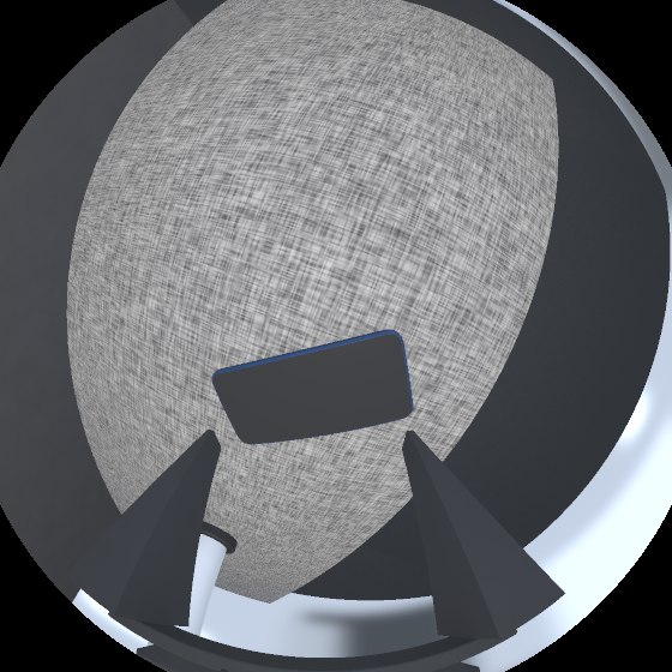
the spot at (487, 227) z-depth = 0.145 metres.
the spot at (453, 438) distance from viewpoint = 0.192 metres.
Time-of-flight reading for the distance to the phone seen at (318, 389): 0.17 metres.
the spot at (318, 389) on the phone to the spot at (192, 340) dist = 0.114 metres.
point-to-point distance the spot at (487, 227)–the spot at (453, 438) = 0.189 metres.
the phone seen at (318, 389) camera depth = 0.17 metres.
